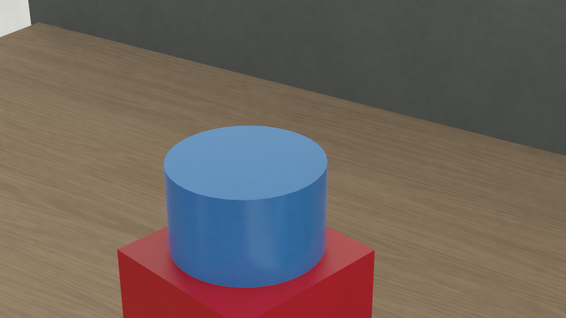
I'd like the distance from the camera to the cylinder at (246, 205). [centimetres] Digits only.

23.6

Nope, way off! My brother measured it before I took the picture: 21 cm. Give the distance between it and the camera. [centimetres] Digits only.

21

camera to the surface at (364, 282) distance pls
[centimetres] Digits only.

23.4

